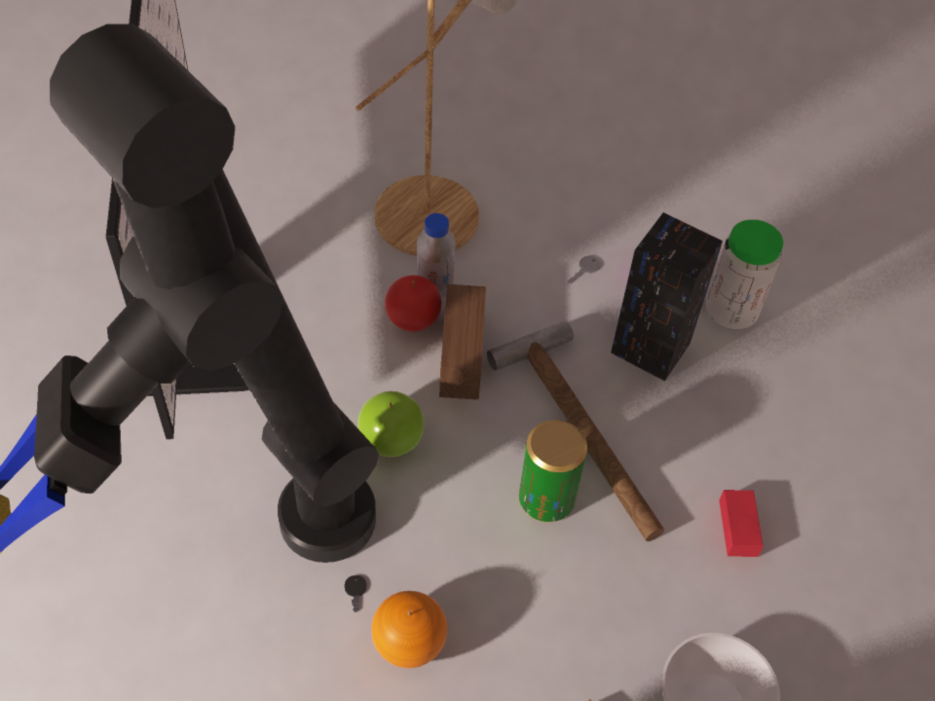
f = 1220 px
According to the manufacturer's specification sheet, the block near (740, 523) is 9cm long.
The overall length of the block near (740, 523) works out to 9cm.
